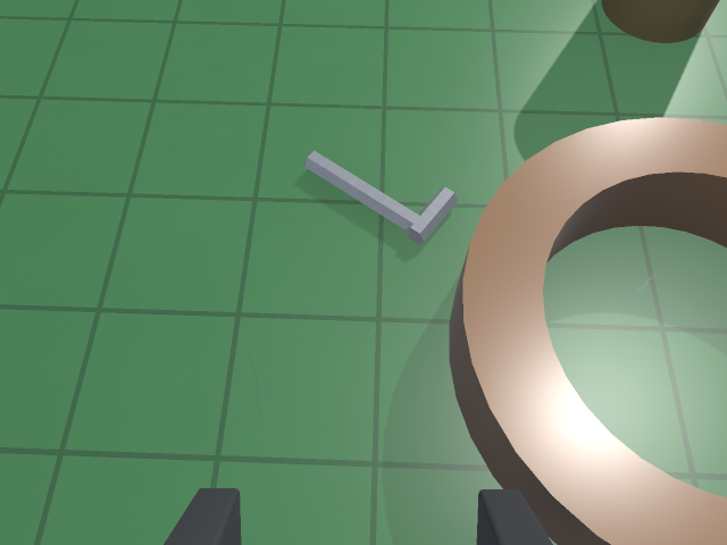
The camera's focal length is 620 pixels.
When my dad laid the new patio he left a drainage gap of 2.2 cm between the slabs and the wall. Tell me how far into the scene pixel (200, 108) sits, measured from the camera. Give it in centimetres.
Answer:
19 cm
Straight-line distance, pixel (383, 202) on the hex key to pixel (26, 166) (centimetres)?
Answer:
10.5 cm
